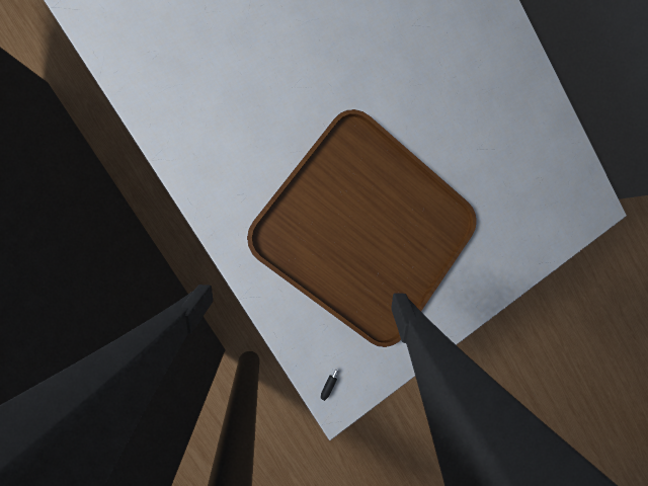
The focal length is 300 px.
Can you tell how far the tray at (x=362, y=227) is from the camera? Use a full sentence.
The camera sees the tray at (x=362, y=227) at a depth of 42.7 centimeters.

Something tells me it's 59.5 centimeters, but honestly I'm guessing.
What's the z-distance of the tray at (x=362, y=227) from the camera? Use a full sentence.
The range from the camera to the tray at (x=362, y=227) is 42.7 centimeters.

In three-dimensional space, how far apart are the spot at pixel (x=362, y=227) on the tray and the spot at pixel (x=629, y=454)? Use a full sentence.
A string stretched from the spot at pixel (x=362, y=227) on the tray to the spot at pixel (x=629, y=454) would measure 239 centimeters.

